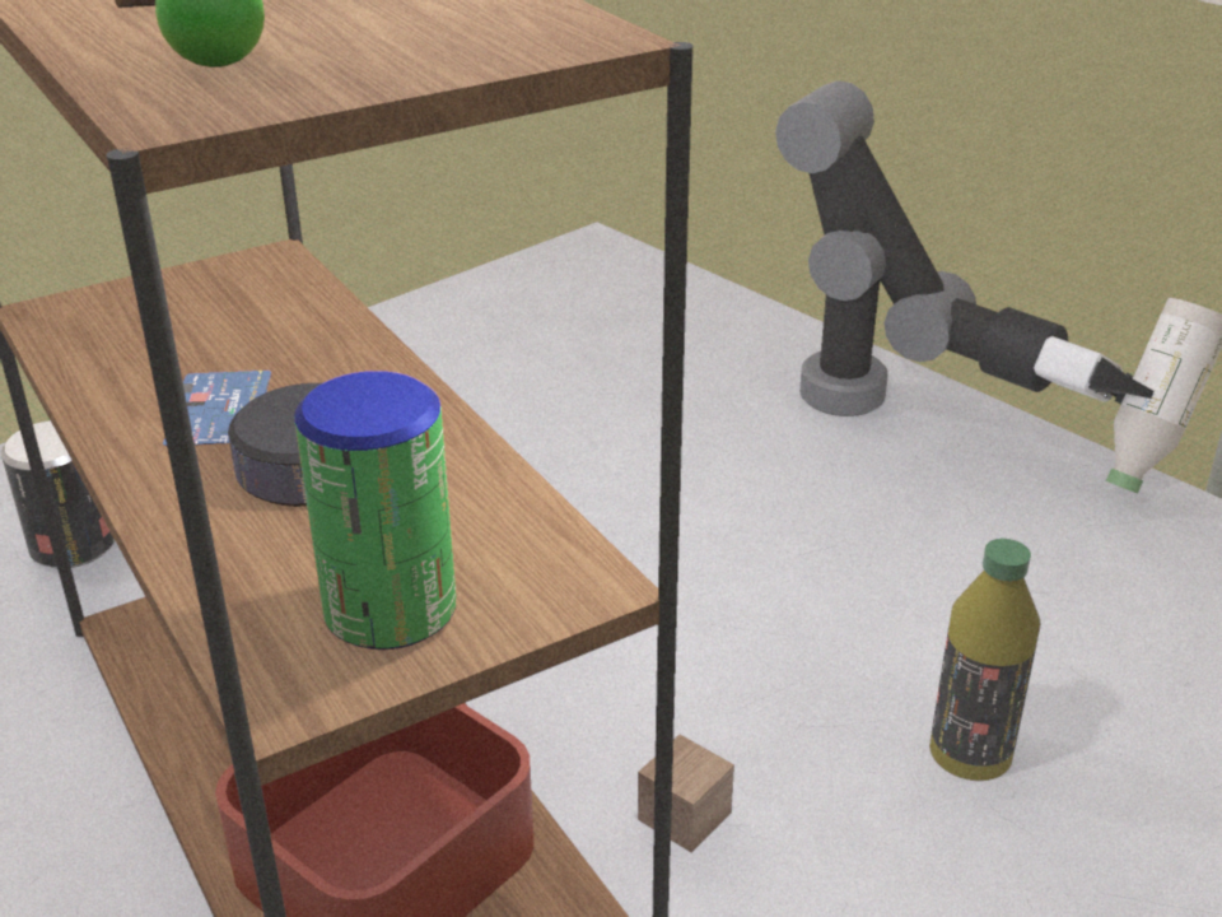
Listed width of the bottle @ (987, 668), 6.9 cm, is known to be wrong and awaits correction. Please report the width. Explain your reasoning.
Depth ~ 97.0 cm
Edges: (944, 650), (1031, 668)
Span in pixels = sqrt((1031 - 944)**2 + (668 - 650)**2) = 89 px
Focal length ~ 1420 px
True span = depth * span in pixels / focal length = 97.0 * 89 / 1420 = 6.1 cm
